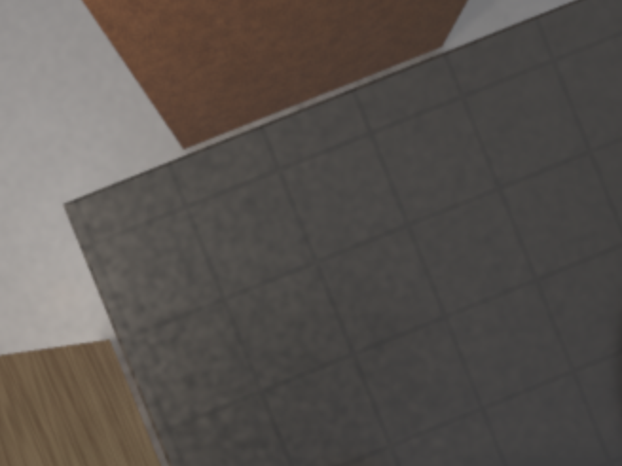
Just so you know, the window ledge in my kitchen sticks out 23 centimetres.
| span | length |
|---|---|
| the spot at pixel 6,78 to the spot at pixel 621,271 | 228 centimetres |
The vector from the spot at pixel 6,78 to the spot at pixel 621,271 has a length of 228 centimetres.
